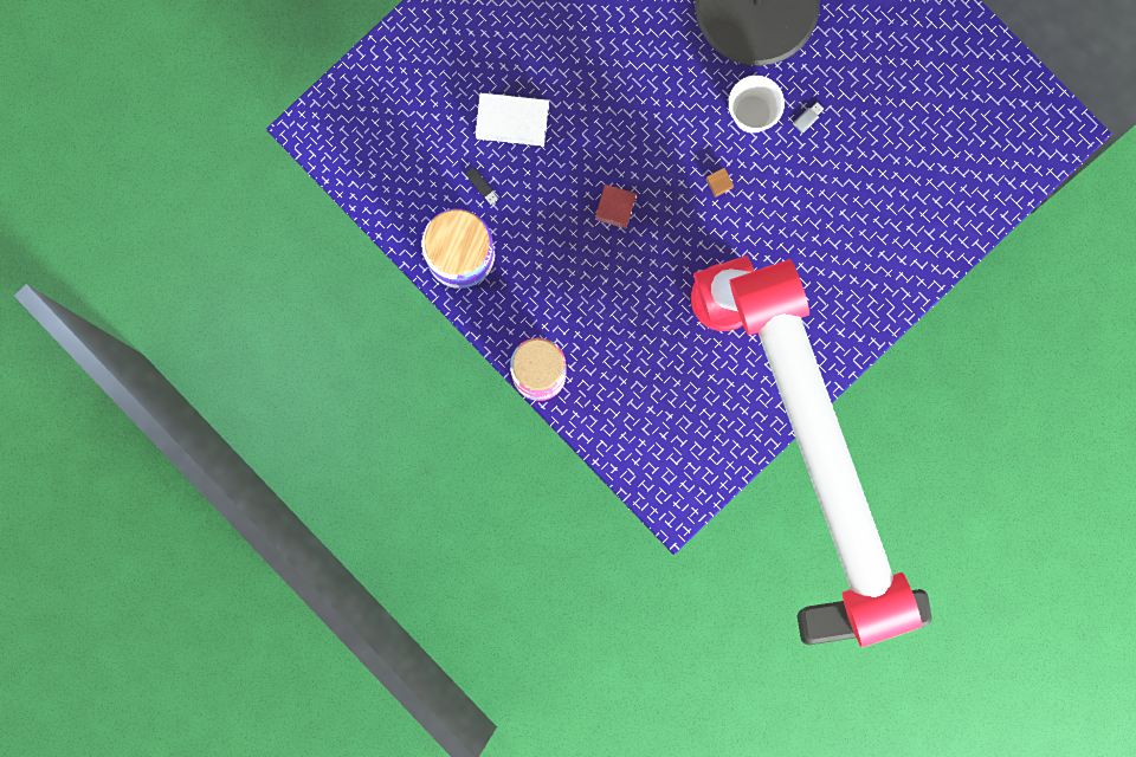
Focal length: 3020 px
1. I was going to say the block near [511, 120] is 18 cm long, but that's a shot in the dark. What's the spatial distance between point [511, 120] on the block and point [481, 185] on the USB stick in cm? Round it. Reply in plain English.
The direct distance between point [511, 120] on the block and point [481, 185] on the USB stick works out to 9 cm.
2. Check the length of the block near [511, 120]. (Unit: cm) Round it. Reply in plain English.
The overall length of the block near [511, 120] works out to 8 cm.
